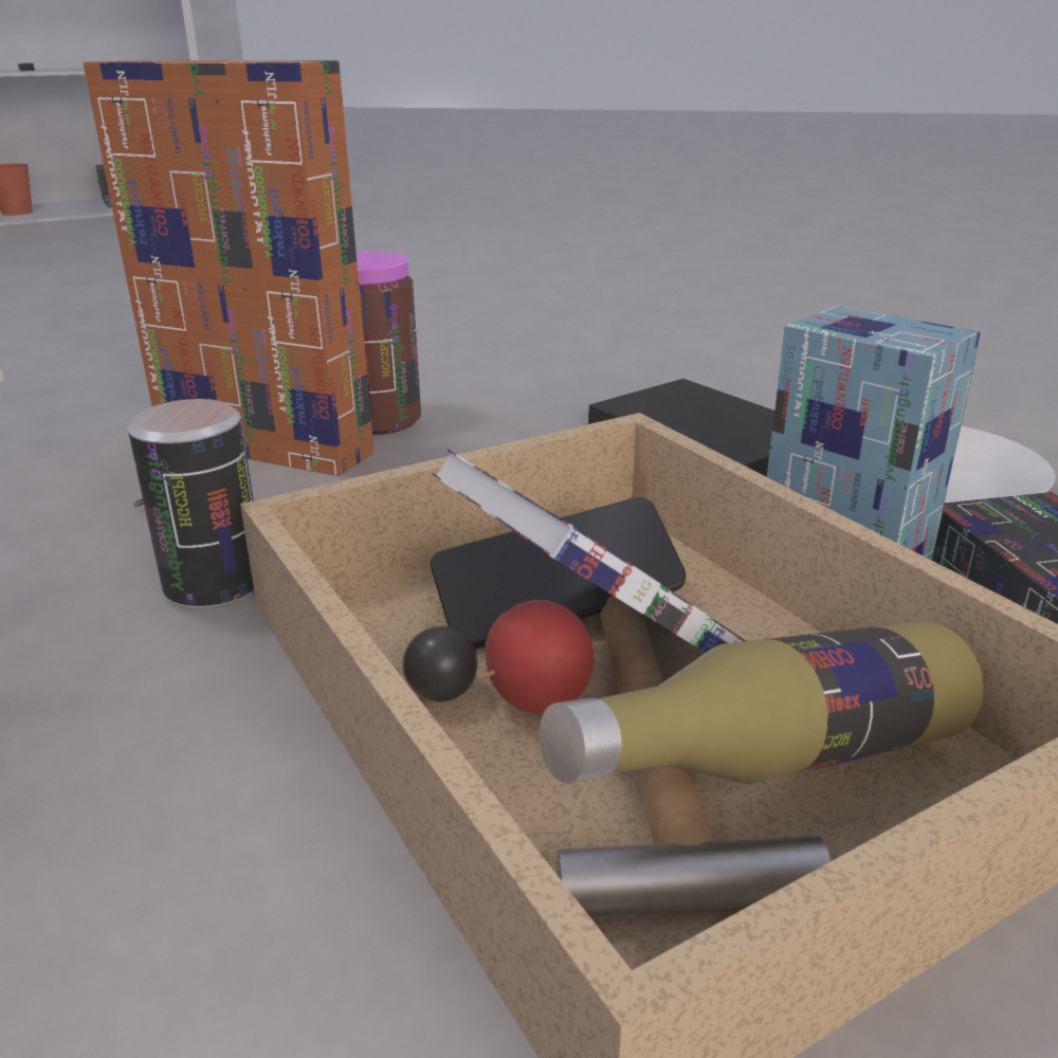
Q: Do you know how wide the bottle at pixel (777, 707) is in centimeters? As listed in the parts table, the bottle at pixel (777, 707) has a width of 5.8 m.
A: Roughly 5.8 cm. The 5.8 m figure must have the wrong number or unit.
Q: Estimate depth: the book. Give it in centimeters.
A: 40.4 cm
